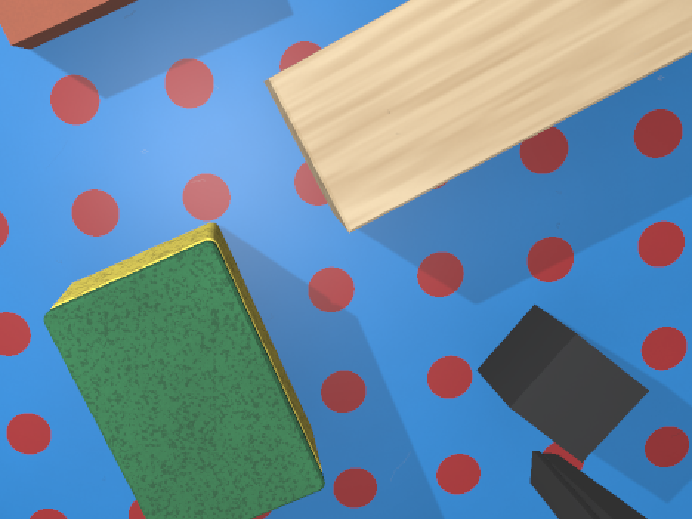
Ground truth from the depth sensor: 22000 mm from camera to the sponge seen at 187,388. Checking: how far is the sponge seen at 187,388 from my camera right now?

I think there's been a mix-up: it looks like 216 mm, not 22000 mm.

